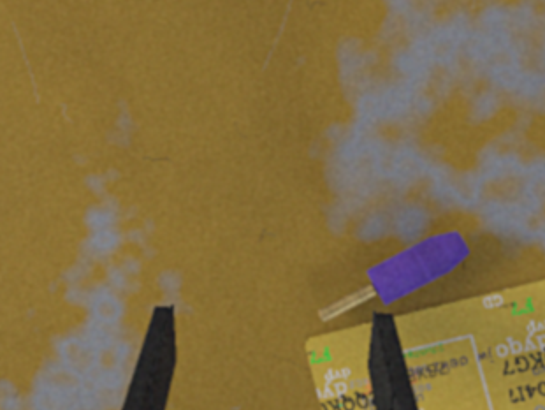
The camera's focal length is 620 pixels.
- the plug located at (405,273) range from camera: 17 centimeters
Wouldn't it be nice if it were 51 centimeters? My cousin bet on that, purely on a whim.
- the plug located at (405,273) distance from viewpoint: 17 centimeters
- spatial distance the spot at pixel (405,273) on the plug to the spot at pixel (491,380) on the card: 4 centimeters
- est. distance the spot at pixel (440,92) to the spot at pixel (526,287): 6 centimeters
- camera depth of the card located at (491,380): 18 centimeters
